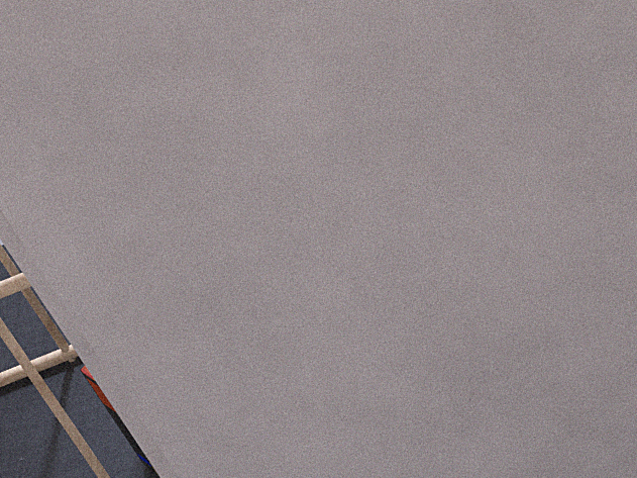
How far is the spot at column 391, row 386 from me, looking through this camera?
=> Around 42.9 in.
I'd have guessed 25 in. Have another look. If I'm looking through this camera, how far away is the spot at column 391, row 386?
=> That's 42.9 in.
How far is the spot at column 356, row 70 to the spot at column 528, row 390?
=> It comes to 6.2 in.
